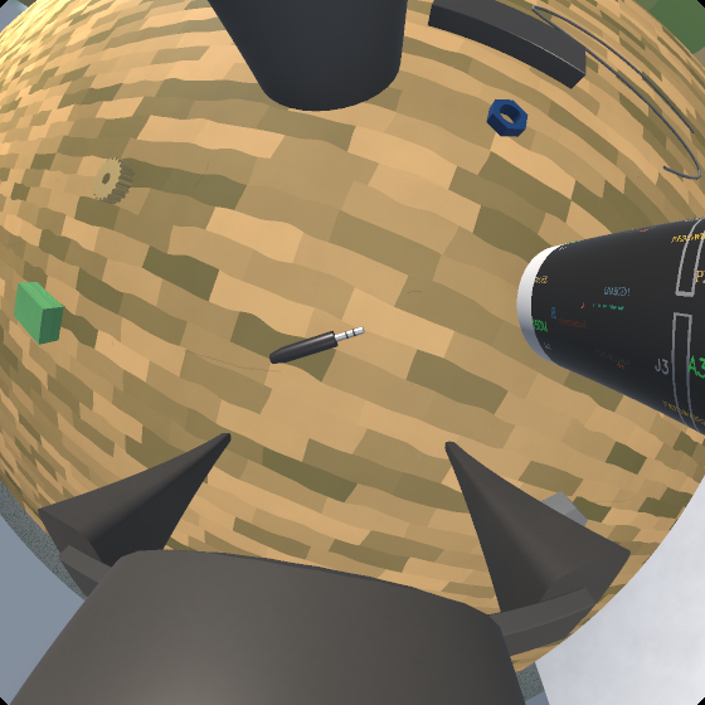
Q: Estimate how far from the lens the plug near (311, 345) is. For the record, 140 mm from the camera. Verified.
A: 140 mm
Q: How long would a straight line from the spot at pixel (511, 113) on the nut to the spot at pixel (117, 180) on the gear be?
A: 226 mm
